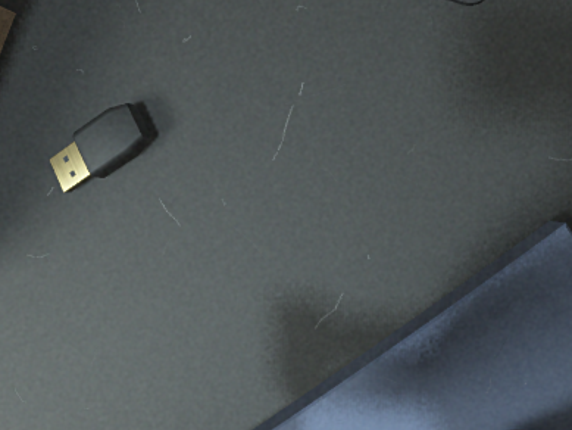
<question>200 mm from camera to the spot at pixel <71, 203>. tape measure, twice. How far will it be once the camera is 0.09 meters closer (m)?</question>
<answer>0.11</answer>
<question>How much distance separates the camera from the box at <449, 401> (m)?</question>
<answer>0.157</answer>
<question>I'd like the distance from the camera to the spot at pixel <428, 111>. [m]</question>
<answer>0.178</answer>
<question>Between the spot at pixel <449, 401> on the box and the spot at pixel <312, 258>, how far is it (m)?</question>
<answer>0.056</answer>
